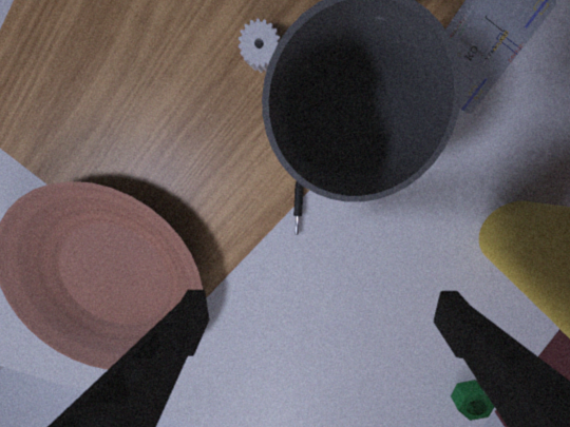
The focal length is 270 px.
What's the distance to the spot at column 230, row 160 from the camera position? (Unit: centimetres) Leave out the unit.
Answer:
23.3
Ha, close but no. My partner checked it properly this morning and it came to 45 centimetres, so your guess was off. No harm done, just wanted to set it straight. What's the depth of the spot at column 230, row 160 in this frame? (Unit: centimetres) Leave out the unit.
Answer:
45
